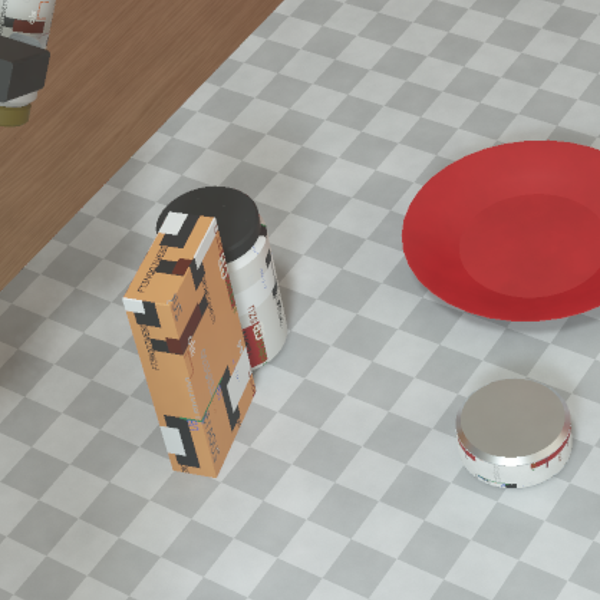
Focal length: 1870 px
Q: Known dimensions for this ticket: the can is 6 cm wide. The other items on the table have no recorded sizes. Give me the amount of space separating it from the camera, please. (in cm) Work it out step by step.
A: Real span ≈ 6.0 cm (from the question)
Opposite edges: (457, 440), (571, 427)
Span in pixels = √((571 − 457)² + (440 − 427)²) = 115 px
Distance = focal length × real span / span in pixels = 1870 × 6.0 / 115 = 97.6 cm
